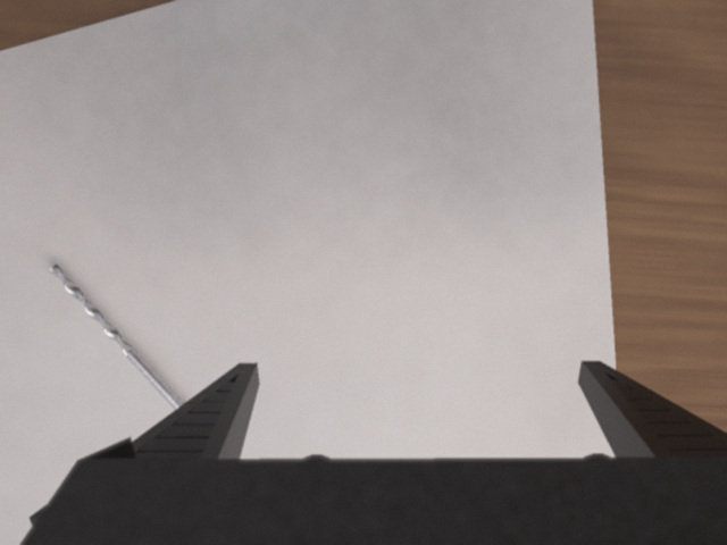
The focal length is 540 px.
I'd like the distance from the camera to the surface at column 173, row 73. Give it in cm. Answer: roughly 12.4 centimetres
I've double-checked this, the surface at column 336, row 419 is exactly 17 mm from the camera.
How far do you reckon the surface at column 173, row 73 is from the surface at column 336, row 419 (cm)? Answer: roughly 10.6 centimetres
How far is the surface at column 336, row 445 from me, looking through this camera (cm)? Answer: roughly 17 centimetres
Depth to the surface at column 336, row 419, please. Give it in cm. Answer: That 17 mm doesn't fit this picture. I'd estimate 16.6 centimetres.
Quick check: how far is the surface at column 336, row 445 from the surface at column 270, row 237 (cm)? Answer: roughly 7.2 centimetres
